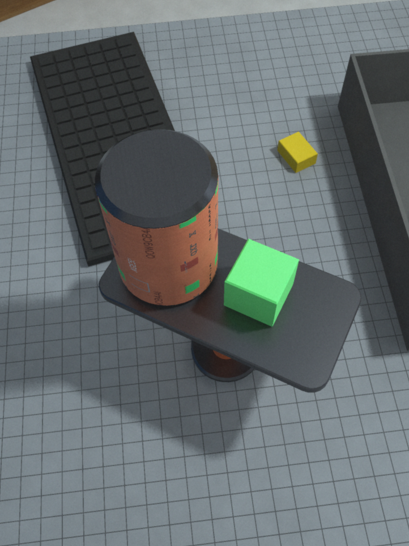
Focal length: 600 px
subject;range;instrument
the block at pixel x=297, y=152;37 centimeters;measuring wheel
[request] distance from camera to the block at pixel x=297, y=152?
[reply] 37 centimeters
